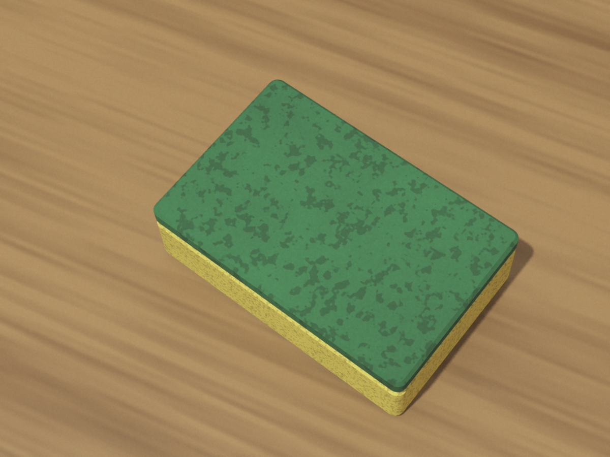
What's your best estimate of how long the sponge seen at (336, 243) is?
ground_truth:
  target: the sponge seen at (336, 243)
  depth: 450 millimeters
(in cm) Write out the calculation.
Distance ~ 45.0 cm (from the question)
Endpoints: (210, 146), (465, 332)
Span in pixels = sqrt((465 - 210)**2 + (332 - 146)**2) = 316 px
Focal length ~ 1220 px
Actual span = distance * span in pixels / focal length = 45.0 * 316 / 1220 = 11.7 cm
